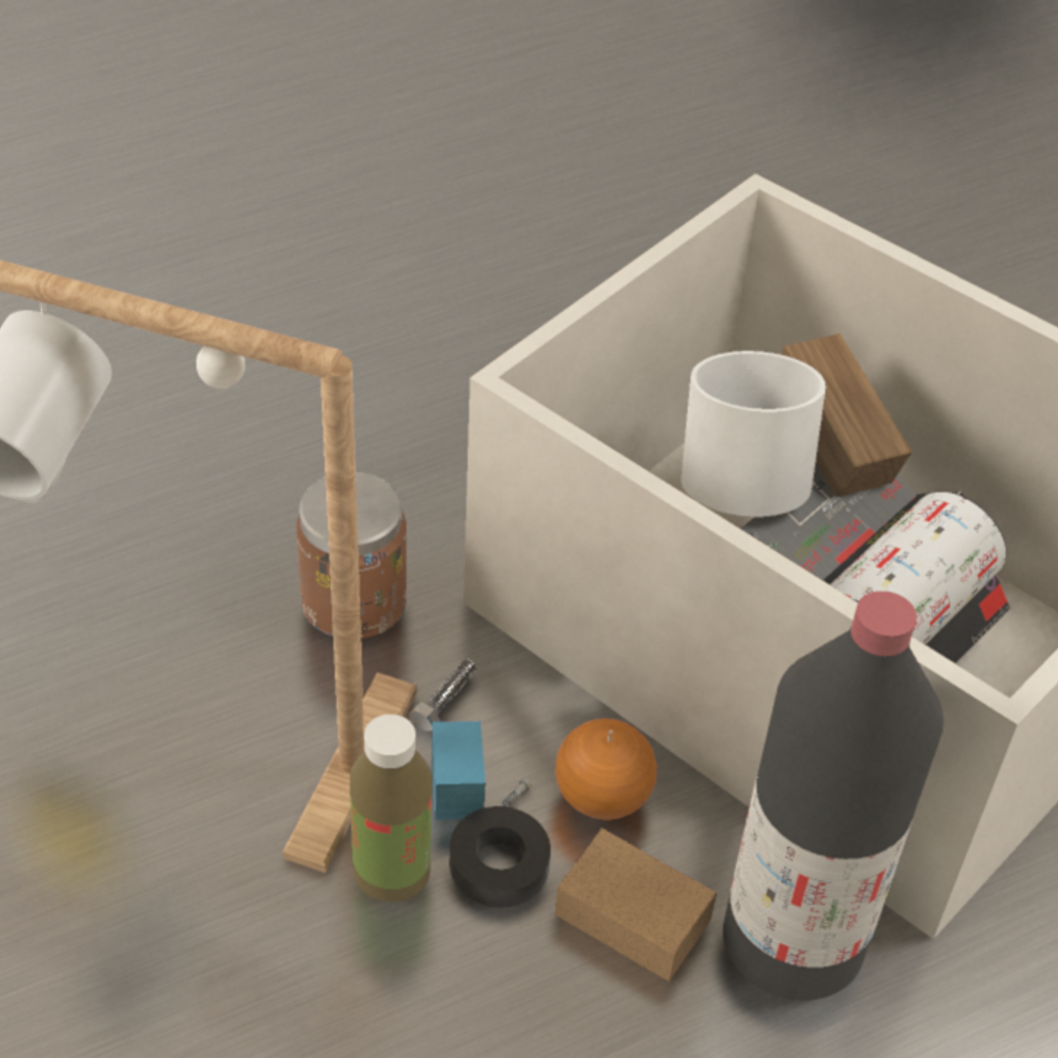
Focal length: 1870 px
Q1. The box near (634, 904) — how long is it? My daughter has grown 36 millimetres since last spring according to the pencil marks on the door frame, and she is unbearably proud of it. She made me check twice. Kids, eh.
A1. 87 millimetres

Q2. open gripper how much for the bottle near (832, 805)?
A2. 84 millimetres

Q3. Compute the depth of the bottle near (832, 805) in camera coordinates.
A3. 993 millimetres

